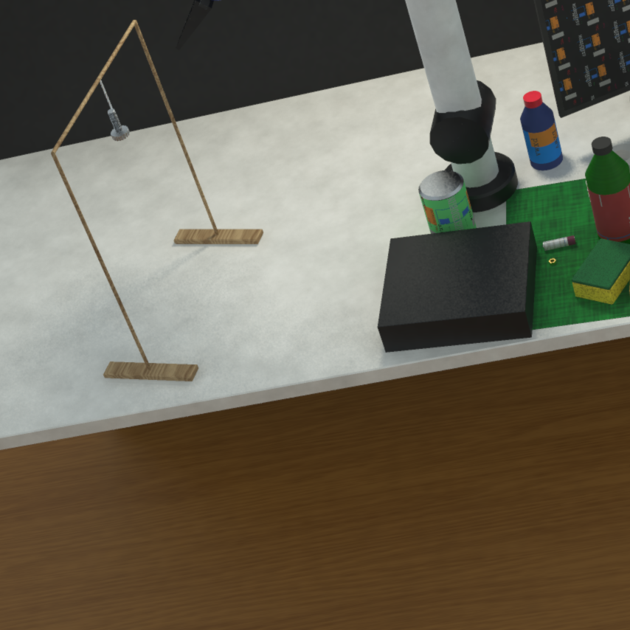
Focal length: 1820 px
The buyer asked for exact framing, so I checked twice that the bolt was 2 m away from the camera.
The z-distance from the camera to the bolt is 2 m.
